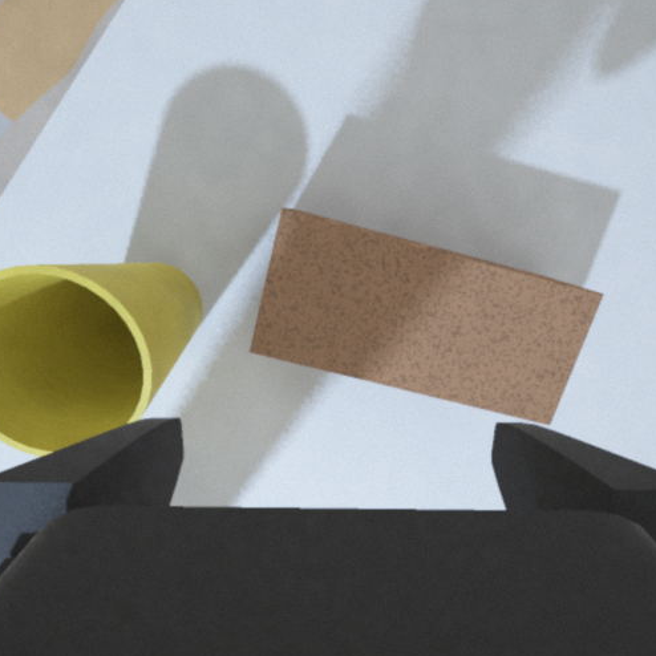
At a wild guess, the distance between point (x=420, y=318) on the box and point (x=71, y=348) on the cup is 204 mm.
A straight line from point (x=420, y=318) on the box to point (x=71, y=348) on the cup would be 170 mm long.
